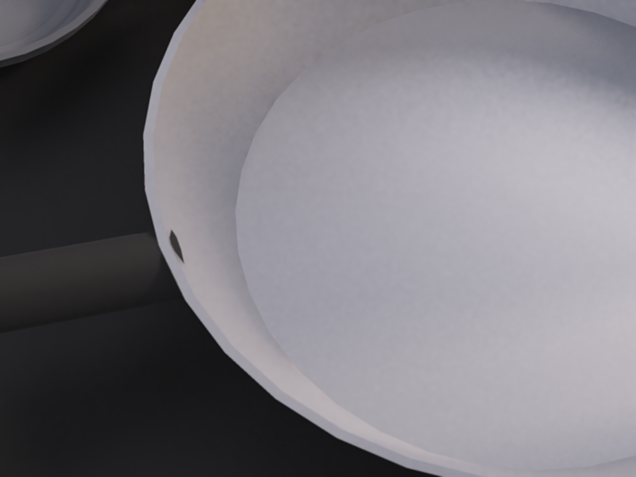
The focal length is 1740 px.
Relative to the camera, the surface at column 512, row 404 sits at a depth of 53.2 cm.
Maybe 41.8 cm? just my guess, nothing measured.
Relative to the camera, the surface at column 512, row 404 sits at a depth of 53.2 cm.
